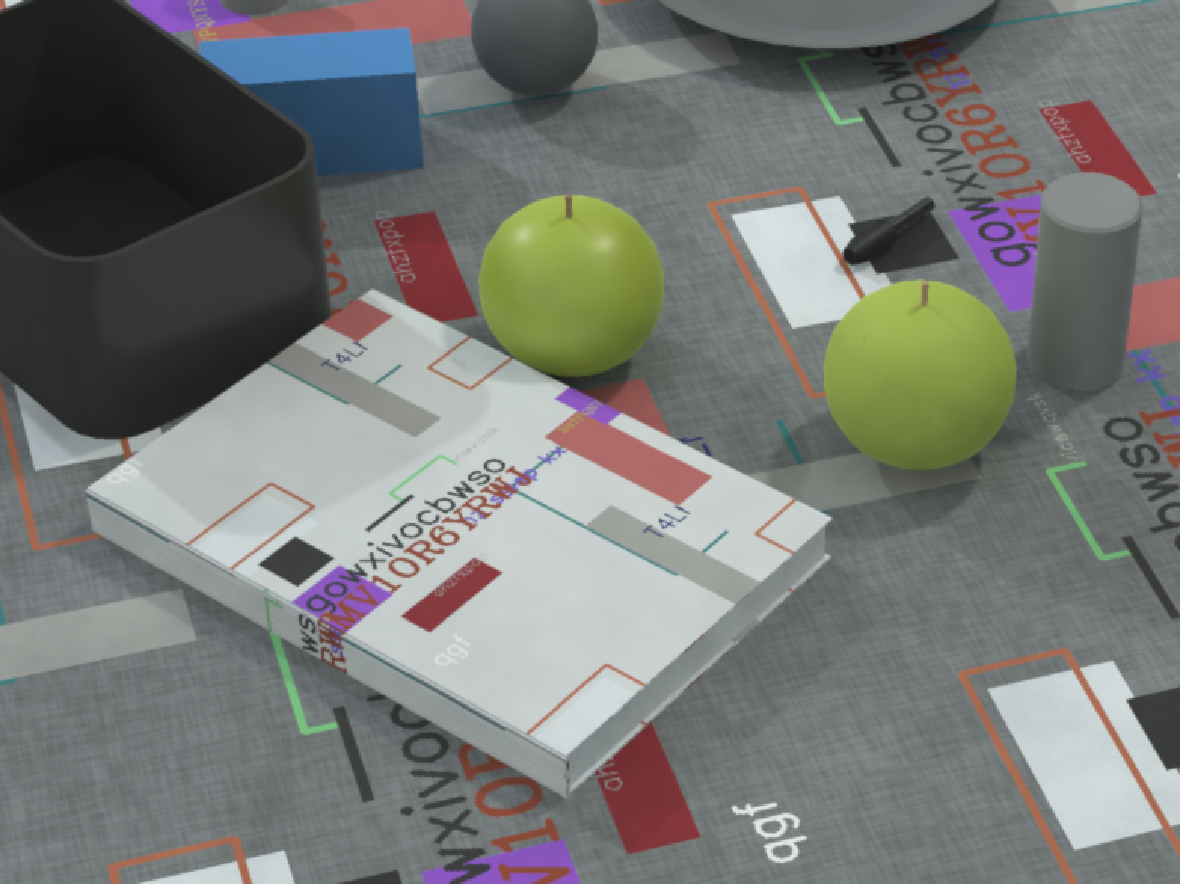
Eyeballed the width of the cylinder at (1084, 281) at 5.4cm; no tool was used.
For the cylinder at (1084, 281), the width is 4cm.
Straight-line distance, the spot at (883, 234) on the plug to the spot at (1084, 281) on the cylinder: 12.8cm.
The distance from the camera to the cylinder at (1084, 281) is 120.7cm.
